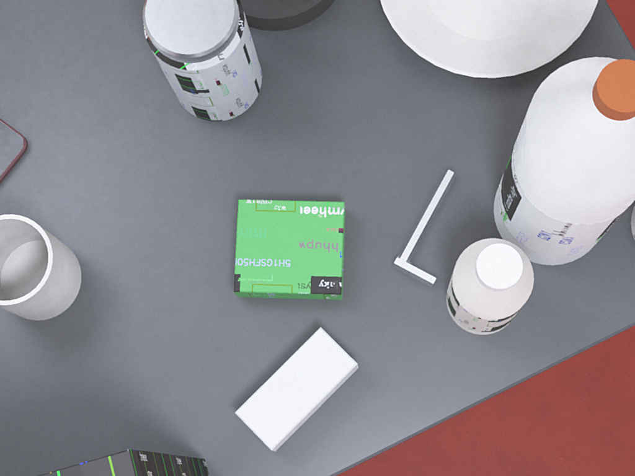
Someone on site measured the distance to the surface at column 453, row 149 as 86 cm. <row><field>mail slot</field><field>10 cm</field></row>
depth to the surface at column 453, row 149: 86 cm.
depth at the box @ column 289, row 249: 82.7 cm.
